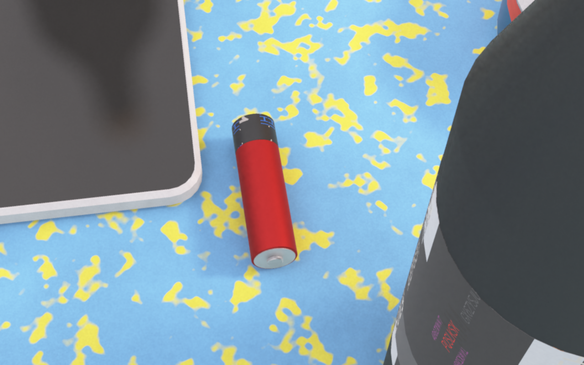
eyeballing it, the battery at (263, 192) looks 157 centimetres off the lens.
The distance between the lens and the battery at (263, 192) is 29 centimetres.
